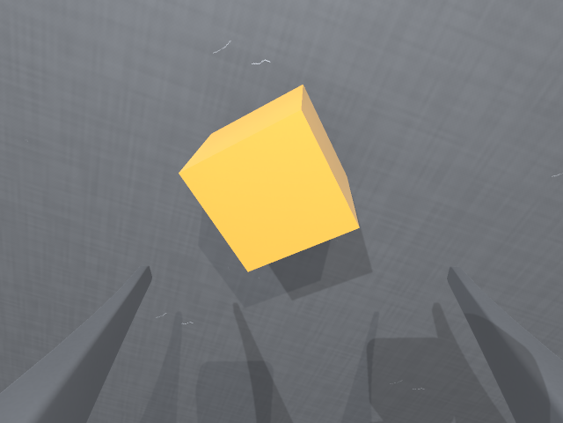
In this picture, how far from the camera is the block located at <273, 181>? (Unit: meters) Depth: 0.12 meters.
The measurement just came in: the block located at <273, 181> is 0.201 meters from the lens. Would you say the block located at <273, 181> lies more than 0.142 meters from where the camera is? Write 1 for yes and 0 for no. 1
